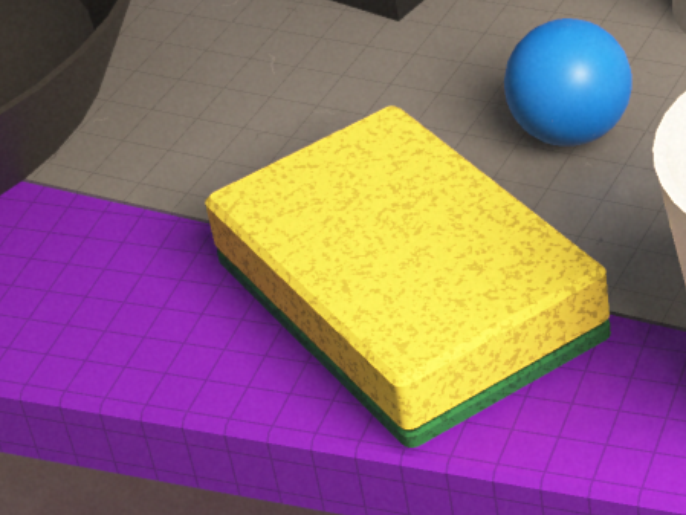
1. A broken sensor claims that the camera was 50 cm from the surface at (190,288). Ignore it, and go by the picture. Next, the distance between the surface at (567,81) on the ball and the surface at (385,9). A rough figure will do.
12 cm.
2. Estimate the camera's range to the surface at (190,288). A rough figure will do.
61 cm.
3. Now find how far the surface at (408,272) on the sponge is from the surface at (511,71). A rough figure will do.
9 cm.
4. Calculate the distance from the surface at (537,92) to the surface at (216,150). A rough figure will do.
11 cm.
